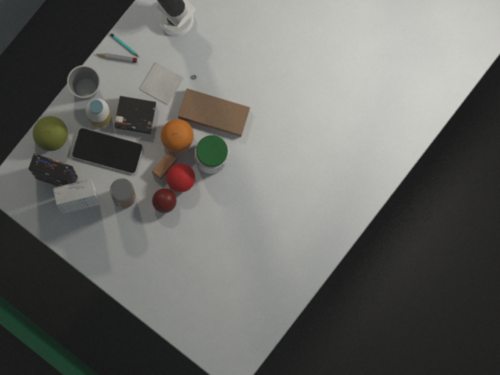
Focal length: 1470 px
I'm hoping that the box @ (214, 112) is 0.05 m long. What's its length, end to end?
0.15 m
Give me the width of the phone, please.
0.07 m
